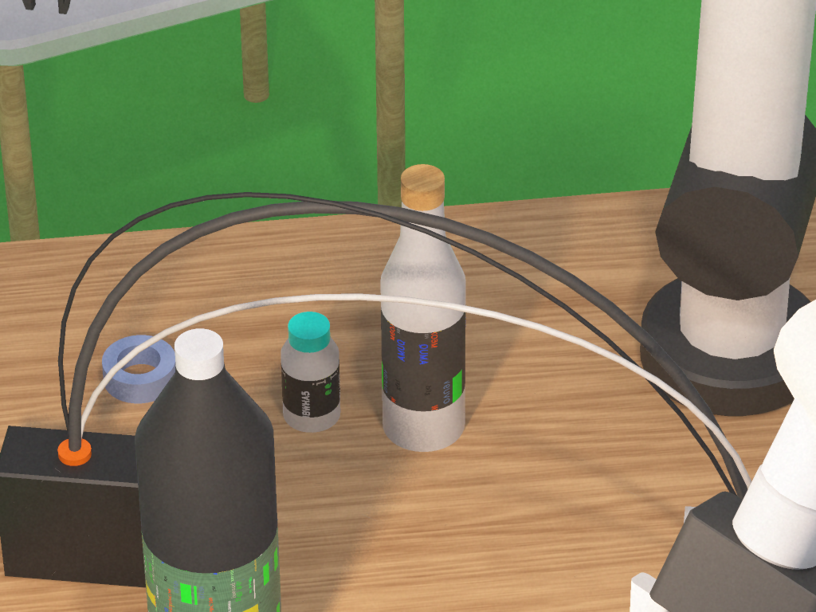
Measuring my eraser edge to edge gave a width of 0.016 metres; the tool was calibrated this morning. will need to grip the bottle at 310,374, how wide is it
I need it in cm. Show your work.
Depth ≈ 254.9 cm
Endpoints: (281, 373), (338, 371)
Apparent span = √((338 − 281)² + (373 − 371)²) = 57 px
Focal length ≈ 3540 px
True span = depth × apparent span / focal length = 254.9 × 57 / 3540 = 4.1 cm
